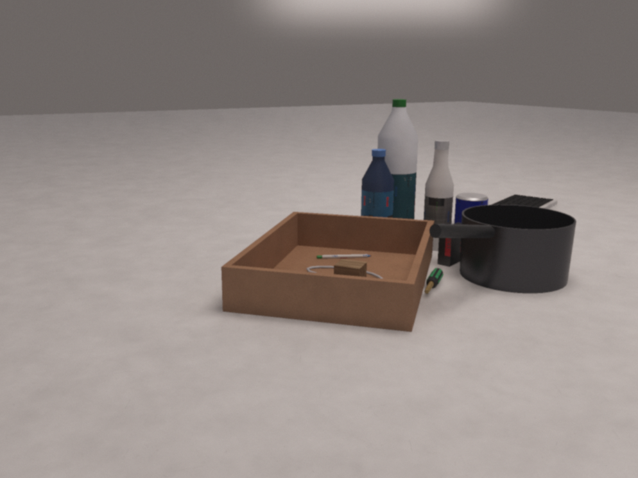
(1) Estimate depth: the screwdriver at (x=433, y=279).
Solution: 110 cm
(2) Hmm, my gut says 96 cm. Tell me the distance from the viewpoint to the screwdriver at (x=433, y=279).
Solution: 110 cm
